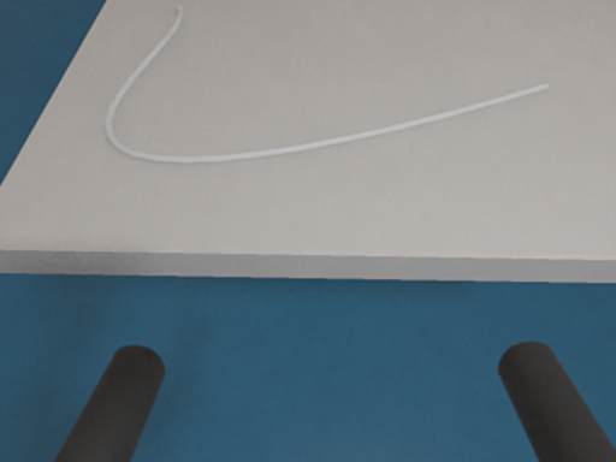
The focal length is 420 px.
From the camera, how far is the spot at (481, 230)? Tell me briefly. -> Maybe 236 millimetres.
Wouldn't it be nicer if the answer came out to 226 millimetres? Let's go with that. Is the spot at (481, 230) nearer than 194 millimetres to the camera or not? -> No.
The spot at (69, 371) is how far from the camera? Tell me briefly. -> 890 millimetres or so.
